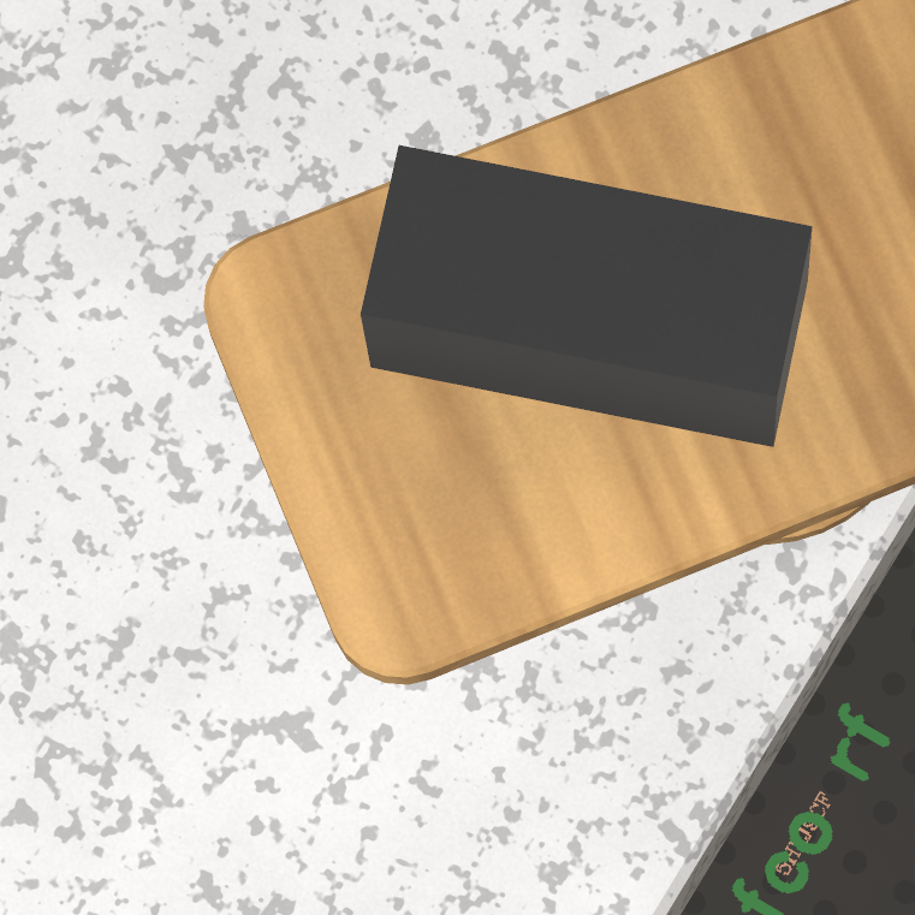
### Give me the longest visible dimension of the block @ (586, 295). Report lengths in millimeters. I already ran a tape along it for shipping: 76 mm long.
76 mm

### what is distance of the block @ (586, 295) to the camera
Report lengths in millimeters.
About 1025 mm

